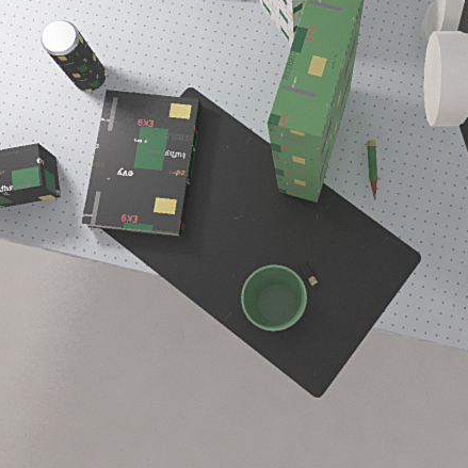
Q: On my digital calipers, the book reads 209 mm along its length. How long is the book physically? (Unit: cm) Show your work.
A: True span ≈ 20.9 cm (as stated)
So the length is 20.9 cm.
